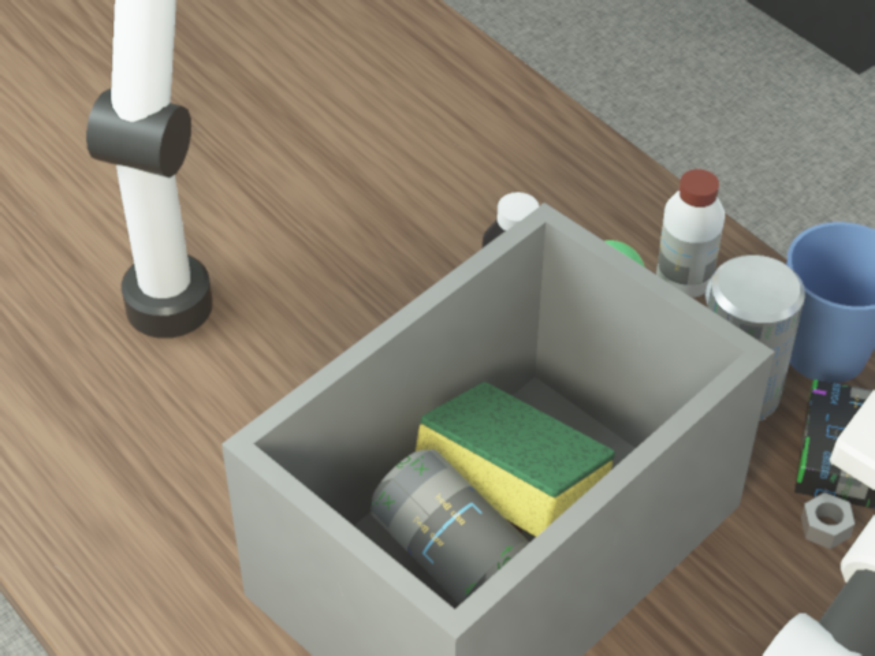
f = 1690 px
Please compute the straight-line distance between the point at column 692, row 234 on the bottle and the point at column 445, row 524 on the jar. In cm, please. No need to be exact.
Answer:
About 36 cm.
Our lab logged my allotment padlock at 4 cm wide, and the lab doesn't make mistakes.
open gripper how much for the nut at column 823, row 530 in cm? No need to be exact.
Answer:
Just about 4 cm.
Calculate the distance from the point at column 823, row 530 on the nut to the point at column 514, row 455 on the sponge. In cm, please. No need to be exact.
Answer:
Estimated: 24 cm.
